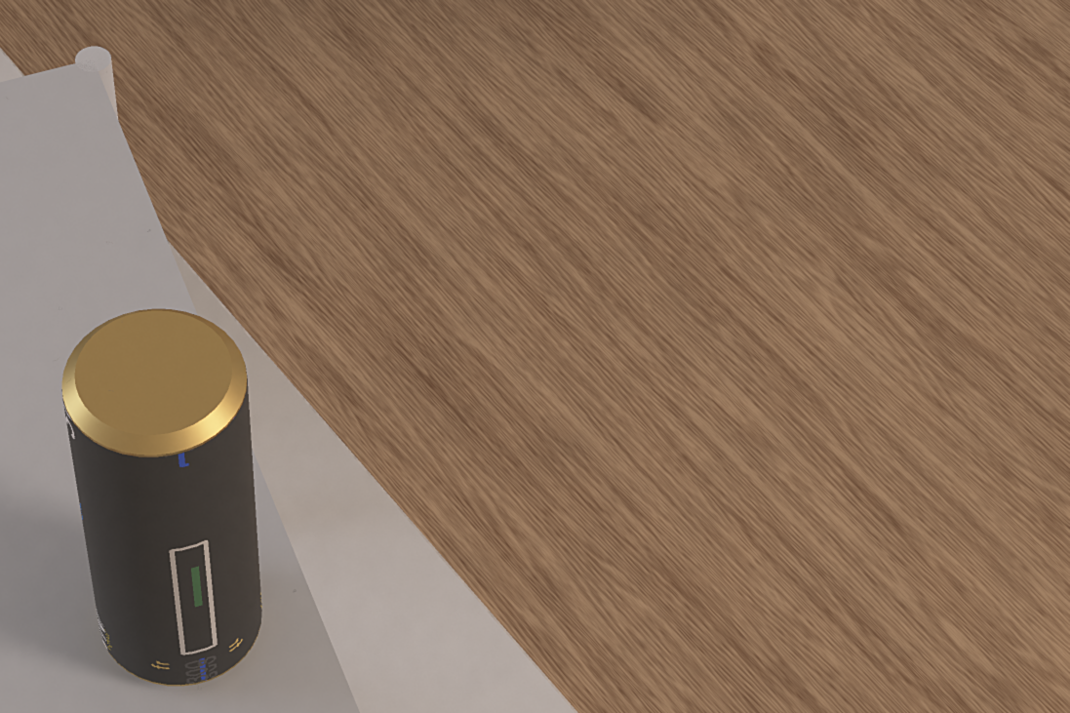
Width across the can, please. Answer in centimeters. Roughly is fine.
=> 5
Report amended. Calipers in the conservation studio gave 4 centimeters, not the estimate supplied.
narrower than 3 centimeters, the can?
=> No.
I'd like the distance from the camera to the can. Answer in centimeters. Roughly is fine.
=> 56
